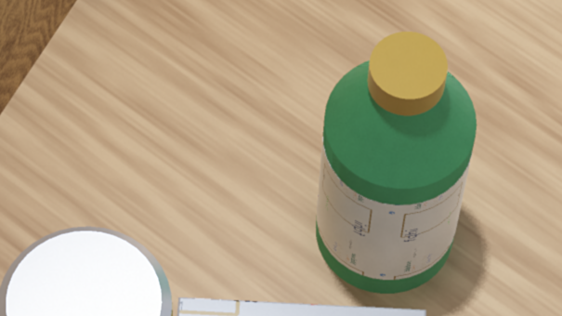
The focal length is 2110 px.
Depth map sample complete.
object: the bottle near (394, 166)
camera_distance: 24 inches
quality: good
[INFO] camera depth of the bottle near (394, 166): 24 inches.
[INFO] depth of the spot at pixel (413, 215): 24.8 inches.
